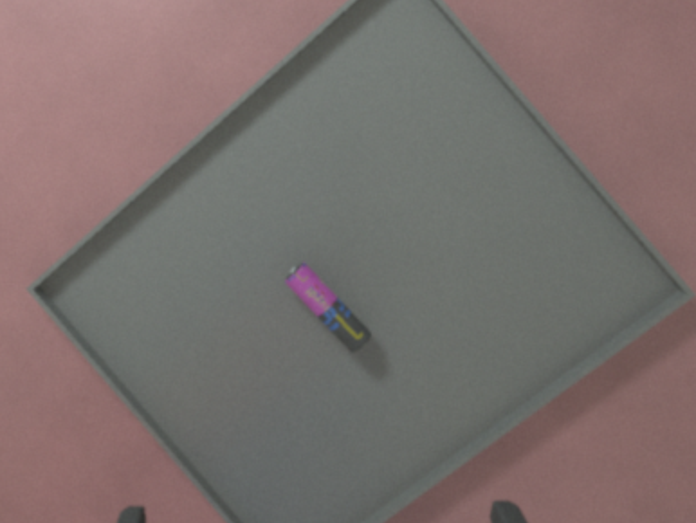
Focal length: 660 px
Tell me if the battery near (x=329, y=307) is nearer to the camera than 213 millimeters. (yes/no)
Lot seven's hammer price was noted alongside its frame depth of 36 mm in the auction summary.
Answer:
No.
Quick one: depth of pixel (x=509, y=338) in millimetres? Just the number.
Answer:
352
